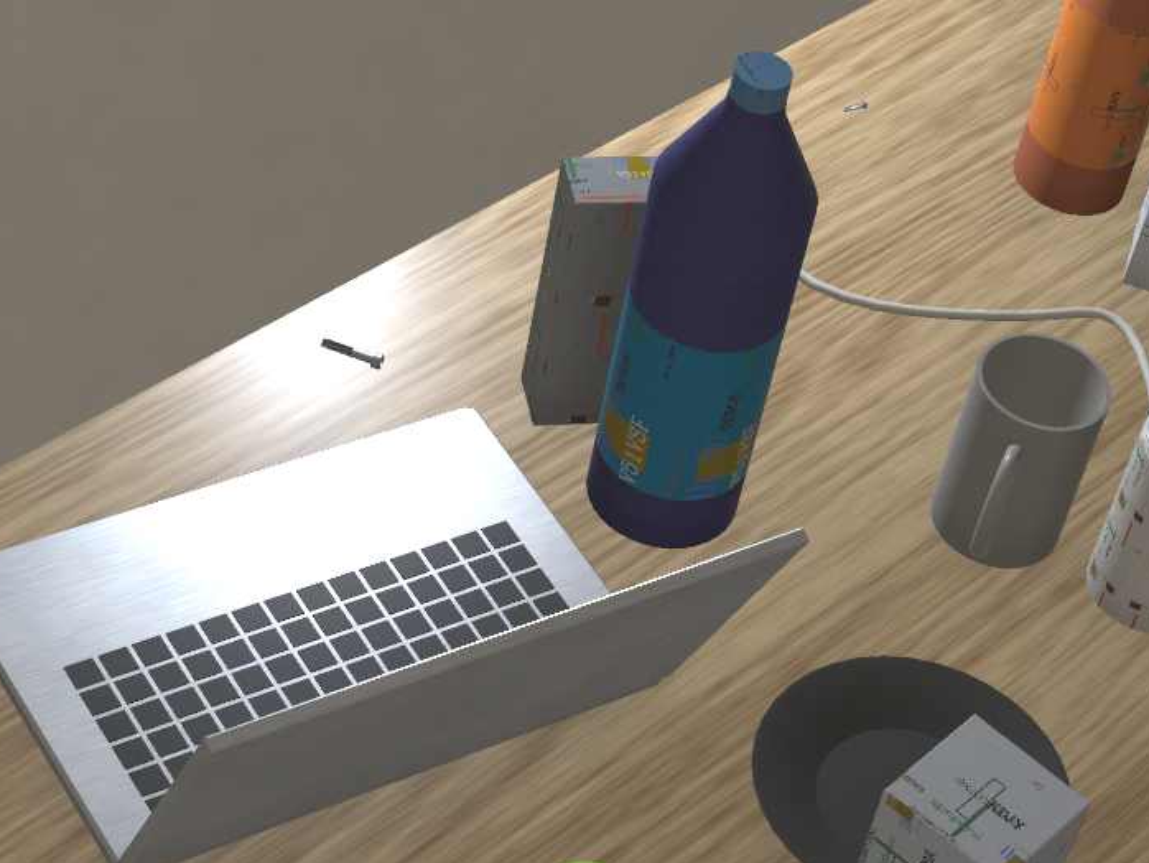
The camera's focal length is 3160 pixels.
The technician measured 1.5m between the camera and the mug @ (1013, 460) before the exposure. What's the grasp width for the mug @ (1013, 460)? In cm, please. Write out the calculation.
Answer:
Depth ≈ 150.0 cm (your figure)
Endpoints: (955, 428), (1084, 472)
Apparent size = sqrt((1084 - 955)^2 + (472 - 428)^2) = 136 px
Physical size = depth * apparent size / focal length = 150.0 * 136 / 3160 = 6.5 cm
